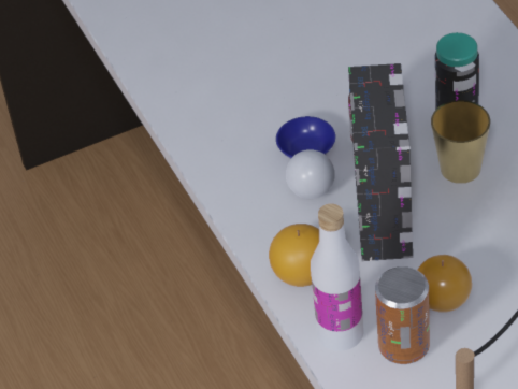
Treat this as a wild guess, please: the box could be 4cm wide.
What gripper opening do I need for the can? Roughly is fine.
about 6cm
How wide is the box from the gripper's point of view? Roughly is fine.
about 7cm
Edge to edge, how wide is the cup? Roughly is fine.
about 7cm
